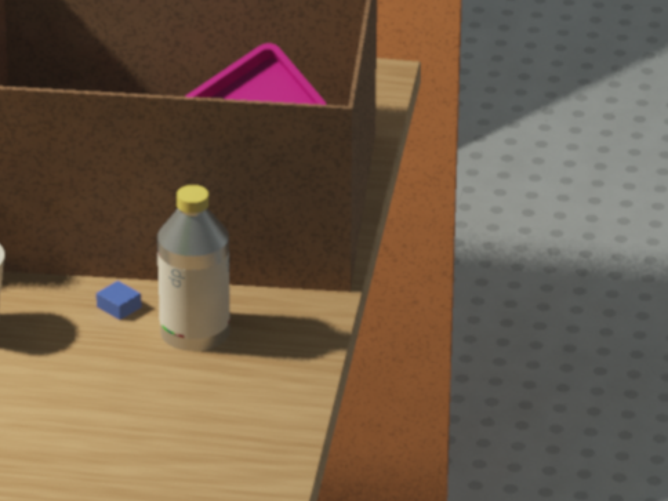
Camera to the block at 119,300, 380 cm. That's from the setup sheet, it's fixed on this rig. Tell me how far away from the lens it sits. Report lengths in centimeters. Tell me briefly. Based on your figure, 380 cm.
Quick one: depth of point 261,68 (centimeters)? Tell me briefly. 398 cm.
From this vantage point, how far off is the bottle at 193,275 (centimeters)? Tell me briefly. 371 cm.
